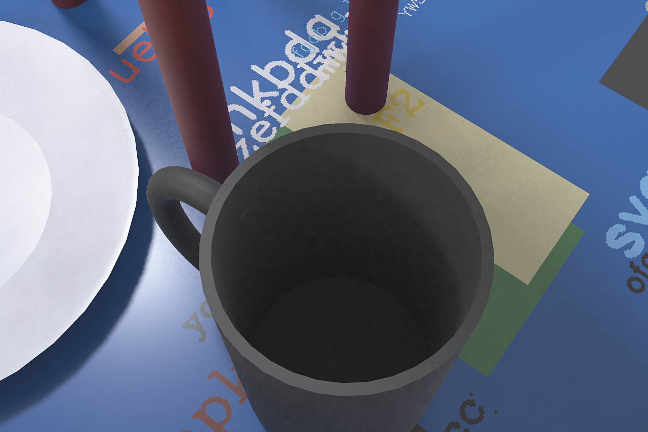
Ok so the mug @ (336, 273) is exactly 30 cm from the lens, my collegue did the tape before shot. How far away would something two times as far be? 60 cm
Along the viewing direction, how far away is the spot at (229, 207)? 20 cm
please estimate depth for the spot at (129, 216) 30 cm
